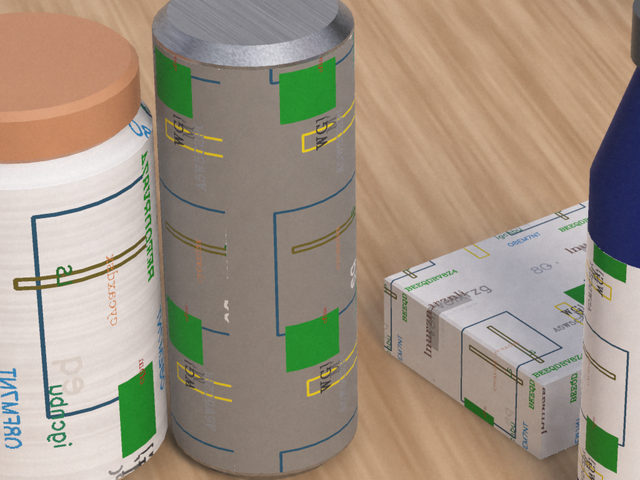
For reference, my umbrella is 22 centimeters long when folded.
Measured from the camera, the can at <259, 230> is 70.8 centimeters away.
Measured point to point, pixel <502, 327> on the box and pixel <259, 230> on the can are 9.7 centimeters apart.
